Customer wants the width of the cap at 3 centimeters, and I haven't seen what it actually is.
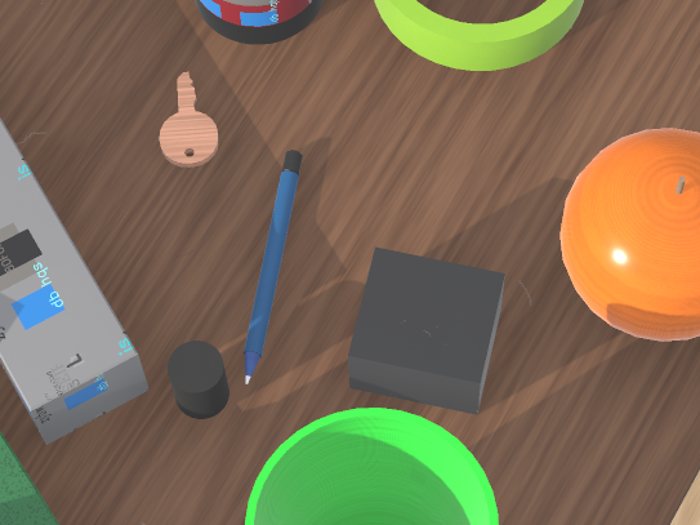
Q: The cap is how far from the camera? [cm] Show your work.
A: Real span: about 2.1 cm
Edges: (172, 385), (225, 374)
Span in the image = sqrt((225 - 172)^2 + (385 - 374)^2) = 54 px
Focal length: about 2120 px
Distance from the camera = focal length * real span / span in the image = 2120 * 2.1 / 54 = 82.4 cm
